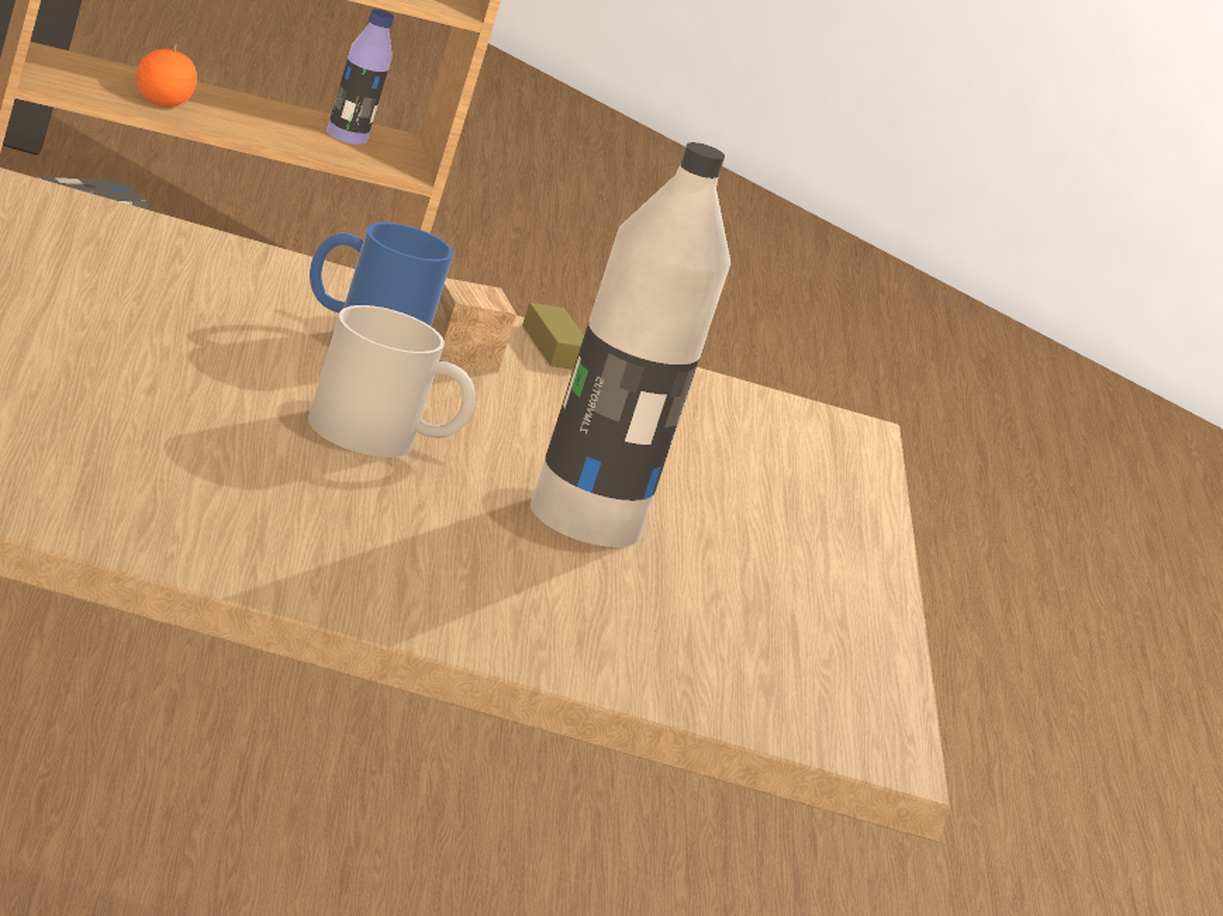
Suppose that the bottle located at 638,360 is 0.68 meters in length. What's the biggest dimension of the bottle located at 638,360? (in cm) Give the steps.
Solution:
Physical size ~ 68.0 cm (from the question)
Answer: 68.0 cm
